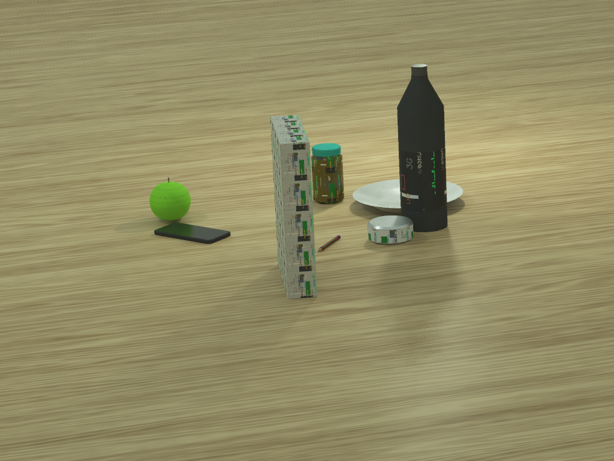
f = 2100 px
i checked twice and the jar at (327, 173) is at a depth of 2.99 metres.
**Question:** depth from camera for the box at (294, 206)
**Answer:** 2.57 metres

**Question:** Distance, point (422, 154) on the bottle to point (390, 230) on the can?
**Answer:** 0.11 metres

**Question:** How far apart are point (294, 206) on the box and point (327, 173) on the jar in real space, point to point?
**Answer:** 0.43 metres

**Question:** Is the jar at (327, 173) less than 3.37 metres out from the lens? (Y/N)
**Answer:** Y

